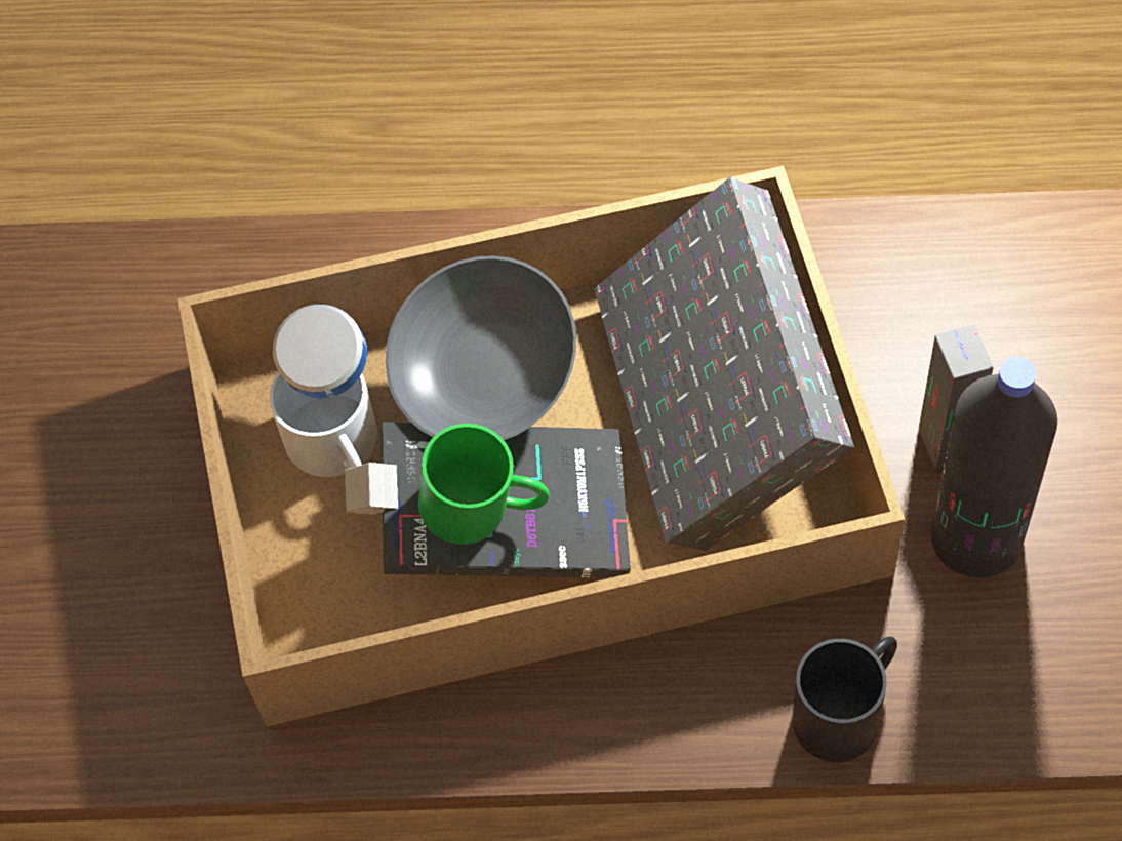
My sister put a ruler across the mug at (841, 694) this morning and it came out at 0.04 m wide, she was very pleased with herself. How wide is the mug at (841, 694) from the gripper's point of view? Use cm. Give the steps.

True size ≈ 4.0 cm, as given
So the width is 4.0 cm.
